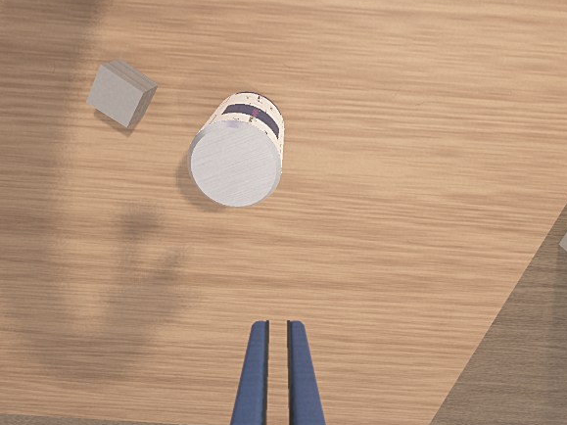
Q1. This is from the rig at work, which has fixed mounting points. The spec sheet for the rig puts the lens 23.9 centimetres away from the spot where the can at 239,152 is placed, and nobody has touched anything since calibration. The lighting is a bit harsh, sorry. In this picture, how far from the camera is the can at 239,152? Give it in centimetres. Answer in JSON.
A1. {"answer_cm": 23.9}

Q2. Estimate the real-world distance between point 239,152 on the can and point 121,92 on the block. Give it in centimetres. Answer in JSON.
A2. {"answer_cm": 13.7}

